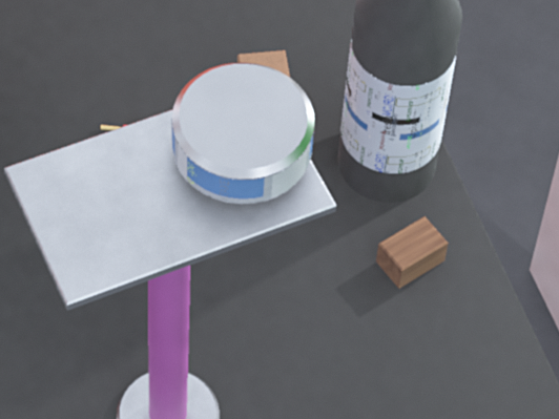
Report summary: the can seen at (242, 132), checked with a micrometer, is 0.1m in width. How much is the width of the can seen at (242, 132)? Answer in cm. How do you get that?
True span = 10.0 cm (as stated)
There's nothing to calculate: the width is 10.0 cm.
